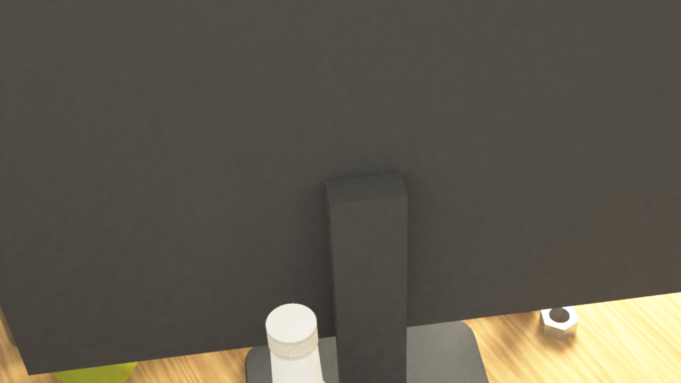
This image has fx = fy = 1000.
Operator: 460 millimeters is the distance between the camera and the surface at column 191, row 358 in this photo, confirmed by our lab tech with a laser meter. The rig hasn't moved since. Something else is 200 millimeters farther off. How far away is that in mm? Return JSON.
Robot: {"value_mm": 660}
